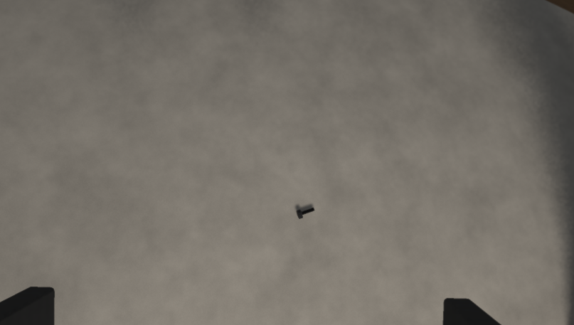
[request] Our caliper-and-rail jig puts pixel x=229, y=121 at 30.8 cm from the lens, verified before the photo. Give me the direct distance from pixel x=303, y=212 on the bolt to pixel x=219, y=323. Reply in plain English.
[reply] 11.1 cm
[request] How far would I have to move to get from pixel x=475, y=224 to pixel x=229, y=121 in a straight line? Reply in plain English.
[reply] Straight line: 25.3 cm.
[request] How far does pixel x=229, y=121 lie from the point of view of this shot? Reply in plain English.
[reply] You said it's 30.8 cm.
